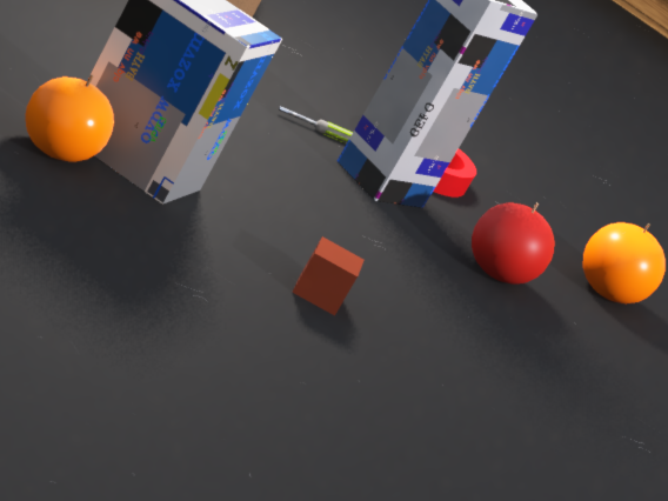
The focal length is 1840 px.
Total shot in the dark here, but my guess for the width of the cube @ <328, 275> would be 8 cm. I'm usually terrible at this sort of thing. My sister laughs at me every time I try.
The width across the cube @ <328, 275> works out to 4 cm.
